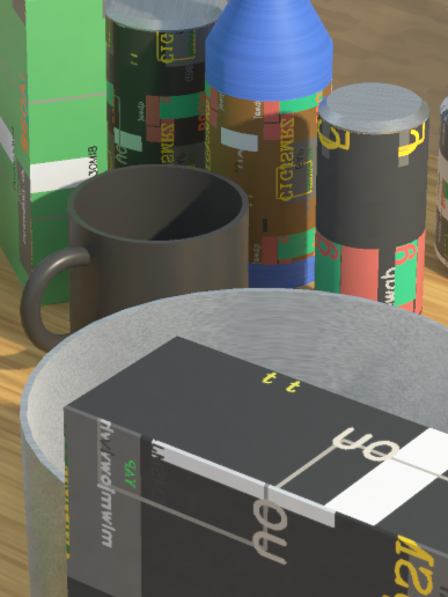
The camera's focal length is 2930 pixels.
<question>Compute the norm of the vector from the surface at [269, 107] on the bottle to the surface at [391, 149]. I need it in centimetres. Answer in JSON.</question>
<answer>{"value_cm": 10.5}</answer>
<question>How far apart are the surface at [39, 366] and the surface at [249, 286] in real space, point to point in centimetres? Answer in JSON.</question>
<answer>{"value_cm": 32.1}</answer>
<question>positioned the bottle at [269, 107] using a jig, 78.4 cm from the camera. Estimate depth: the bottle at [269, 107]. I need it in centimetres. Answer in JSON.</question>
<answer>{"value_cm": 78.4}</answer>
